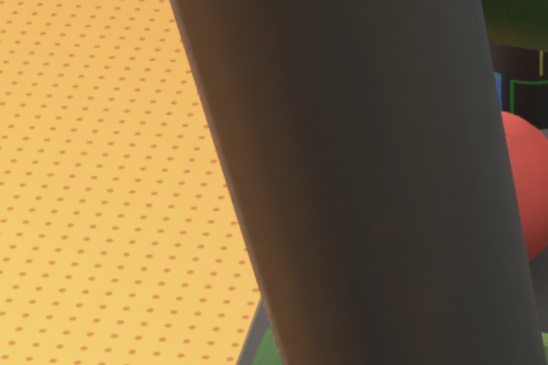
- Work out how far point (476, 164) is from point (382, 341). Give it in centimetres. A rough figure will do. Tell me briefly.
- From point (476, 164) to point (382, 341) it is 6 cm.
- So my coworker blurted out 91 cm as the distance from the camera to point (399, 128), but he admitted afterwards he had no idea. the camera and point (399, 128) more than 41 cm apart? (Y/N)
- Y
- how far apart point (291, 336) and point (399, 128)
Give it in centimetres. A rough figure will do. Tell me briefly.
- A straight line from point (291, 336) to point (399, 128) would be 10 cm long.
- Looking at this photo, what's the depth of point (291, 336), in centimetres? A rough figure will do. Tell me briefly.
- The range from the camera to point (291, 336) is 70 cm.
